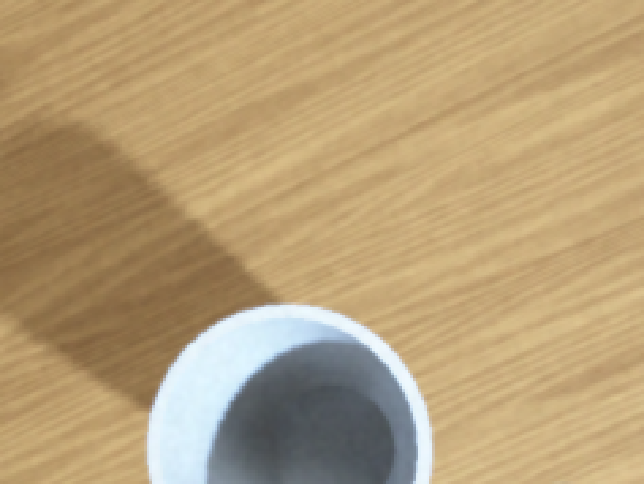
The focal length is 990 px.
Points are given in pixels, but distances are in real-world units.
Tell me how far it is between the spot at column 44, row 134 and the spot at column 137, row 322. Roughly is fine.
Around 3 inches

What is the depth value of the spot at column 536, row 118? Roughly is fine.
Around 13 inches

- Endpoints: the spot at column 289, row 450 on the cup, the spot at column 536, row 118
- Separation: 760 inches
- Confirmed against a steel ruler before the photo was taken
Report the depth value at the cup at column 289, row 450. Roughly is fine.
Around 13 inches

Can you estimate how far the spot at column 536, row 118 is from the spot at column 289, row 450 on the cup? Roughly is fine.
It looks closer to 5 inches, so I'd double-check that 760 inches.

